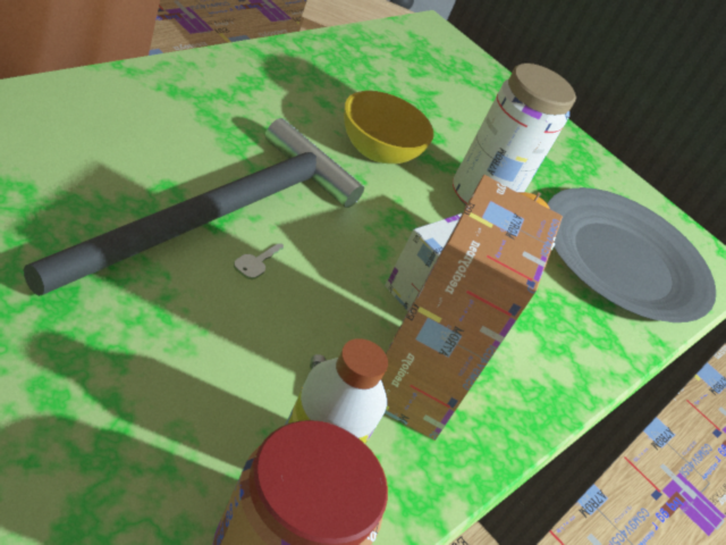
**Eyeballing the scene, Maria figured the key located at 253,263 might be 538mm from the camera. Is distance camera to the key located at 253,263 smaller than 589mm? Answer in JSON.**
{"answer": false}

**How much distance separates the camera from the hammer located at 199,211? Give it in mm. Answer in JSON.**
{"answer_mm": 730}

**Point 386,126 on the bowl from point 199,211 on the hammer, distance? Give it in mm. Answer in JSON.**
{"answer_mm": 288}

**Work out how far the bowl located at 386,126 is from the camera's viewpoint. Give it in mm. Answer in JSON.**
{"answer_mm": 944}

